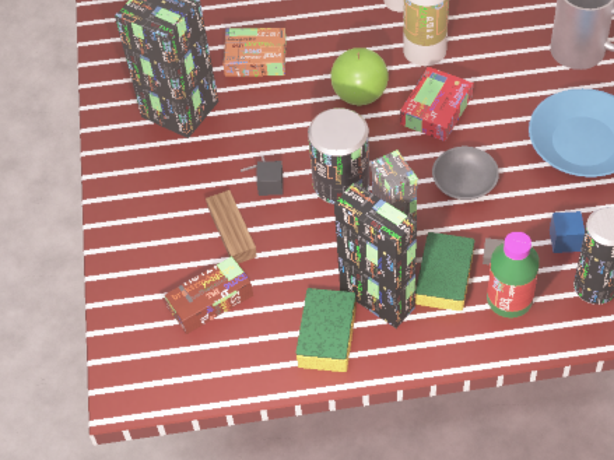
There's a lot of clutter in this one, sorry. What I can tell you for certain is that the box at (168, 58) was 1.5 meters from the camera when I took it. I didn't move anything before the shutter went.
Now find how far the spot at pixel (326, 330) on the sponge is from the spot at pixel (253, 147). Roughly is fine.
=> A string stretched from the spot at pixel (326, 330) on the sponge to the spot at pixel (253, 147) would measure 0.3 meters.
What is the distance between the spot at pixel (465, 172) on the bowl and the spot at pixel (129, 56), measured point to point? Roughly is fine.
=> Taking depth into account, the spot at pixel (465, 172) on the bowl and the spot at pixel (129, 56) are 0.4 meters apart.
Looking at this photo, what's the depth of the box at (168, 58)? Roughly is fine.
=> The z-distance from the camera to the box at (168, 58) is 1.5 meters.
